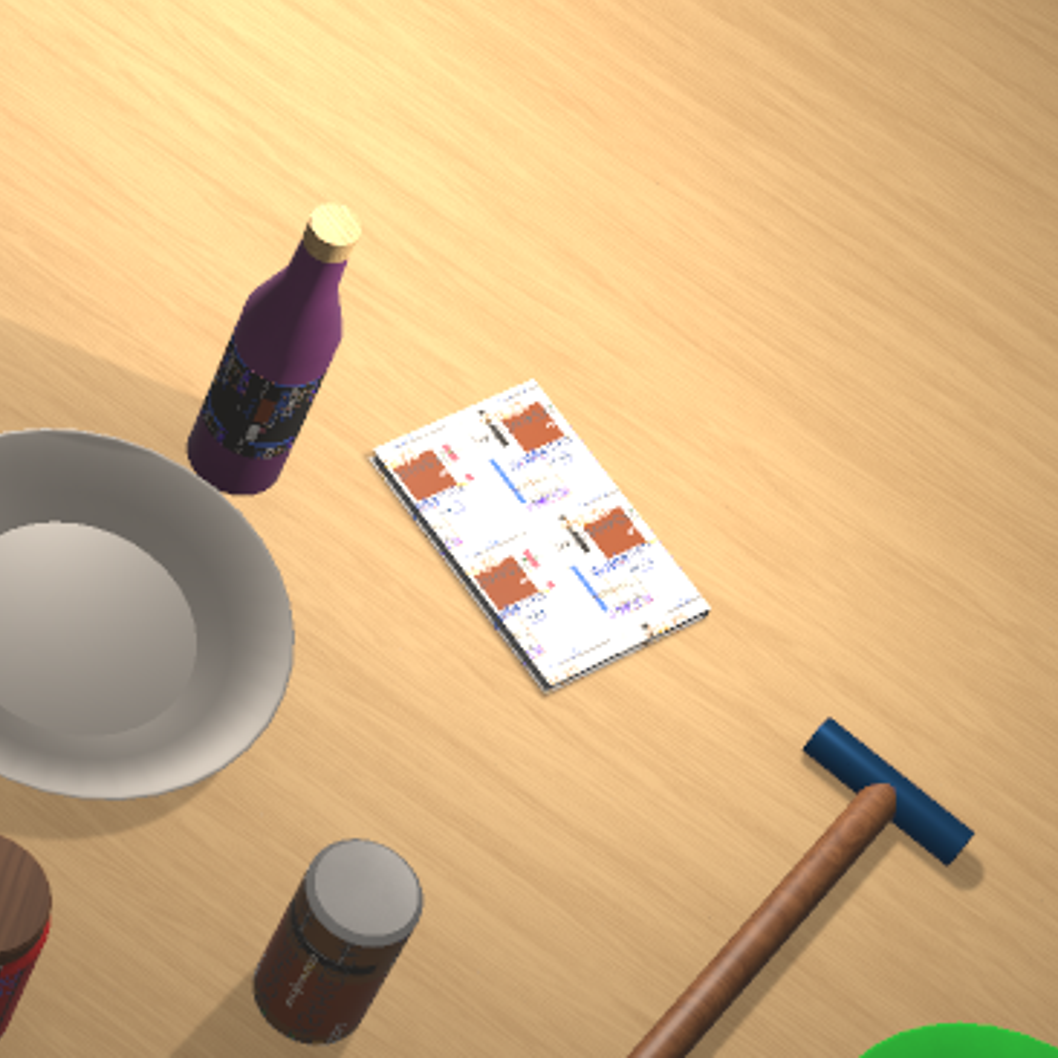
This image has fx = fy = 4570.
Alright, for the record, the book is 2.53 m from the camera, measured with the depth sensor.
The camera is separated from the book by 2.53 m.
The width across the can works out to 0.06 m.
